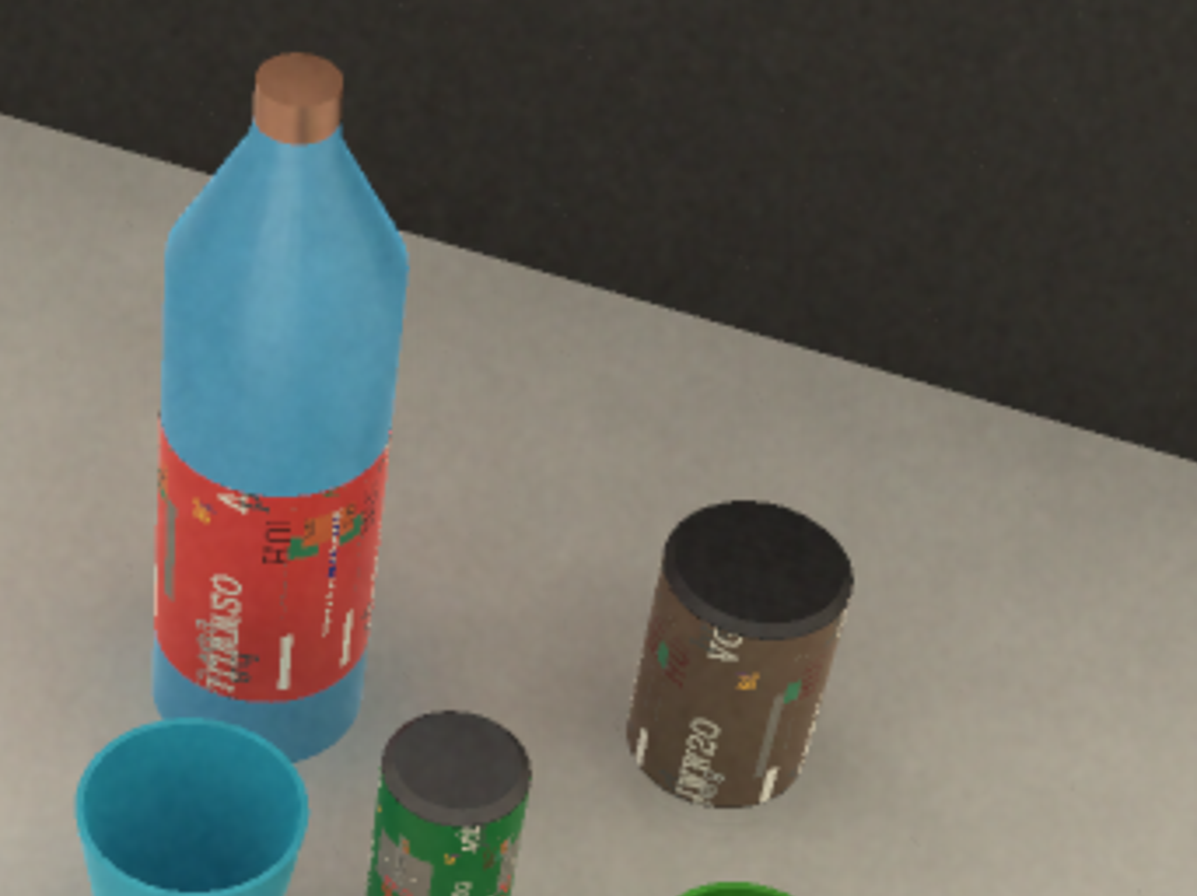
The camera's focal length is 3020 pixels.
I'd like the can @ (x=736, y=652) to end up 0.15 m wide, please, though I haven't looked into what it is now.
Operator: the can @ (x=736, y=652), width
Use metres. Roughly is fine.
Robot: 0.07
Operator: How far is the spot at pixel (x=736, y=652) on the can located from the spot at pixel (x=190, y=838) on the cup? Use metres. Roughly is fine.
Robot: 0.22
